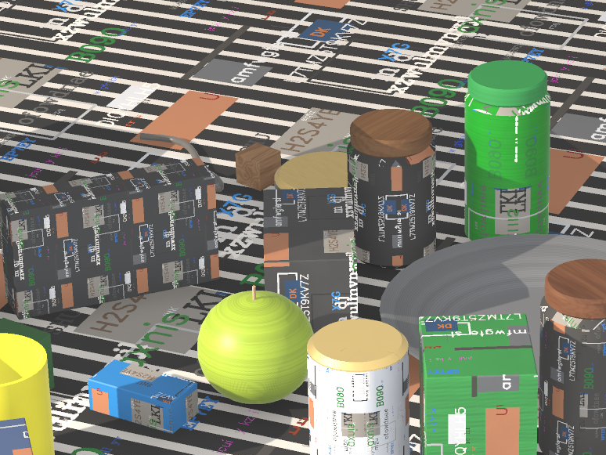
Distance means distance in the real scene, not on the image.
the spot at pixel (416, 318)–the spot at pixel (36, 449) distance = 0.3 m
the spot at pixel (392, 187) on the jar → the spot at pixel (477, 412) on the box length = 0.4 m
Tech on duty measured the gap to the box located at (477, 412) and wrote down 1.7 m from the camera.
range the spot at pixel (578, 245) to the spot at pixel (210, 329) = 0.3 m
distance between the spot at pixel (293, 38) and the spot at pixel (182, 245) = 0.5 m
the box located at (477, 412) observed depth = 1.7 m
